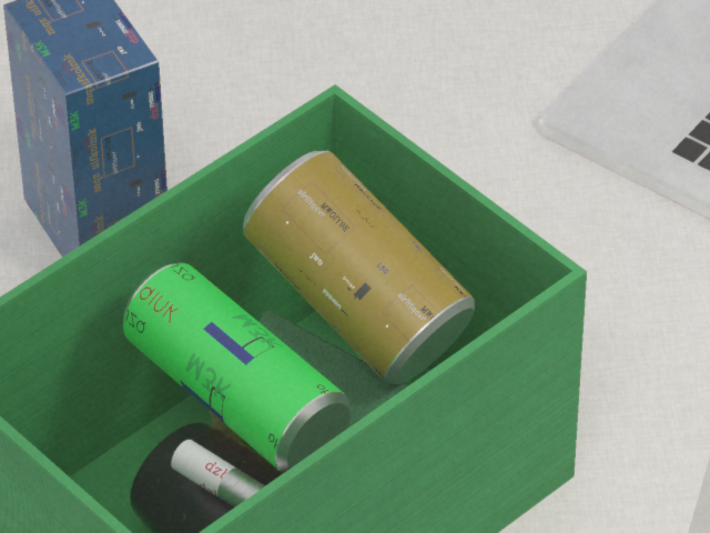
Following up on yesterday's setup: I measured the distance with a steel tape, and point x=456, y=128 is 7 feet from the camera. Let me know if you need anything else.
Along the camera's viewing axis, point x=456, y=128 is 7 feet out.
